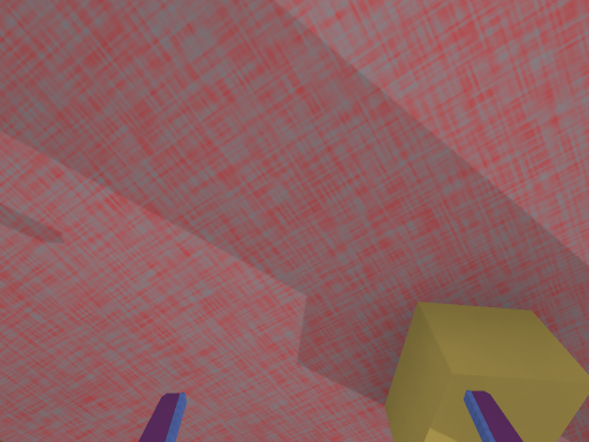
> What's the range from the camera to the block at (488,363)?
14.7 centimetres
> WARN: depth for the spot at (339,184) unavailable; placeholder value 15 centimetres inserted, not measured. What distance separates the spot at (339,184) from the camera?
15.1 centimetres
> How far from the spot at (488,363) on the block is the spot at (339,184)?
9.4 centimetres
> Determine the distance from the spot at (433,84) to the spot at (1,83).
15.7 centimetres
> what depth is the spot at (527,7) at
12.3 centimetres
